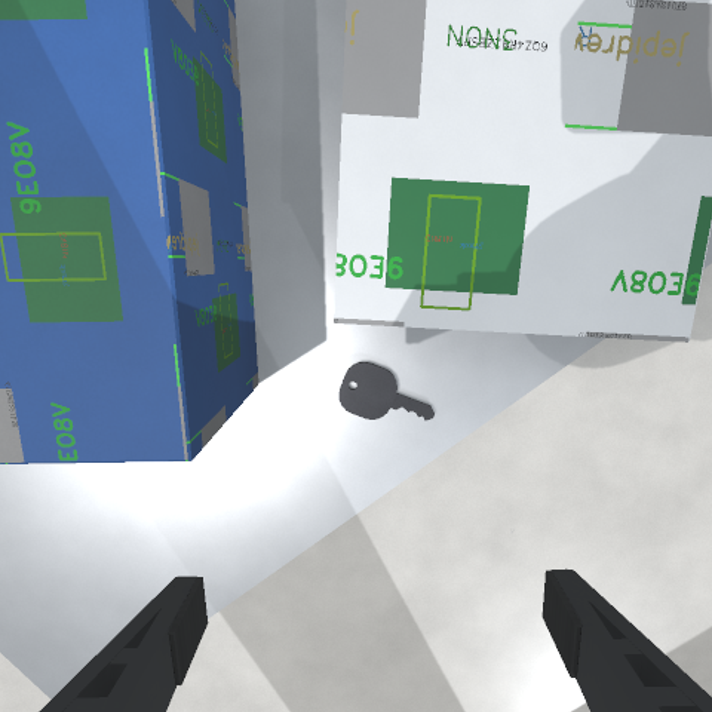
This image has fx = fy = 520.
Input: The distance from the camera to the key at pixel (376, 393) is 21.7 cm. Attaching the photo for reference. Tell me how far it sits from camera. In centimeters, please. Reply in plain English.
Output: The z-distance from the camera to the key at pixel (376, 393) is 21.7 cm.
